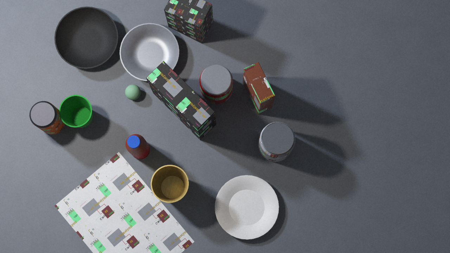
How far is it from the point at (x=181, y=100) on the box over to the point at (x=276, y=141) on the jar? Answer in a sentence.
From the point at (x=181, y=100) on the box to the point at (x=276, y=141) on the jar it is 0.25m.

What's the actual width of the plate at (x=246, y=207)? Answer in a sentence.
For the plate at (x=246, y=207), the width is 0.16m.

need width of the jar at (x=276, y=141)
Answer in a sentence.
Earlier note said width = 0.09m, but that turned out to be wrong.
The jar at (x=276, y=141) measures 0.08m across.

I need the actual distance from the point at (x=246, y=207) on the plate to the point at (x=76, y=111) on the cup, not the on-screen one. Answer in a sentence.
The straight-line distance between the point at (x=246, y=207) on the plate and the point at (x=76, y=111) on the cup is 0.5m.

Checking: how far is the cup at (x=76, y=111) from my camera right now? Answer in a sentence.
The depth of the cup at (x=76, y=111) is 2.21m.

